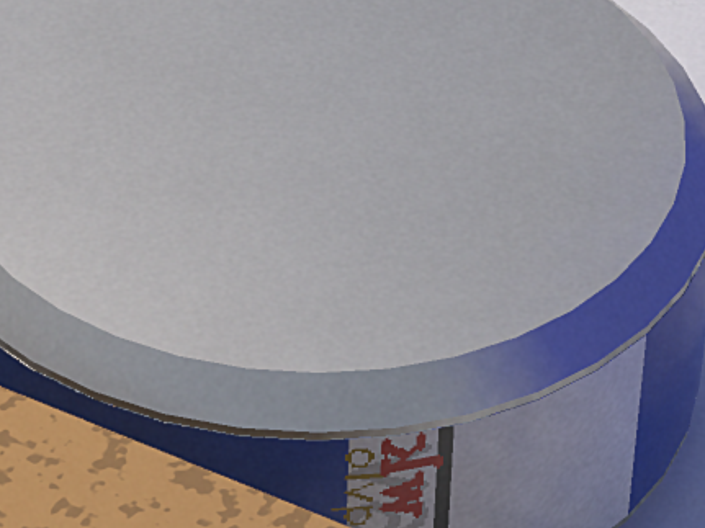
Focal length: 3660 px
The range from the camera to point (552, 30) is 390 millimetres.
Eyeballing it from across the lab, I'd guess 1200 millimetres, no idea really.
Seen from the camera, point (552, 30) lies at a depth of 390 millimetres.
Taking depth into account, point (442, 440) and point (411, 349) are 9 millimetres apart.
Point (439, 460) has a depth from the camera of 353 millimetres.
